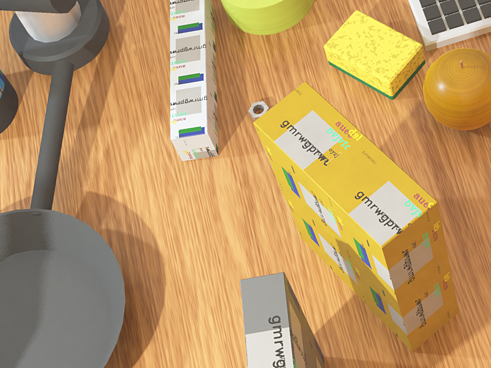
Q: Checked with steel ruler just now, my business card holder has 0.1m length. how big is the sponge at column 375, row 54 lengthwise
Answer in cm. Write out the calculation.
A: Depth ≈ 124.7 cm
Endpoints: (336, 32), (413, 76)
Span in pixels = √((413 − 336)² + (76 − 32)²) = 89 px
Focal length ≈ 1190 px
Physical span = depth × span in pixels / focal length = 124.7 × 89 / 1190 = 9.3 cm
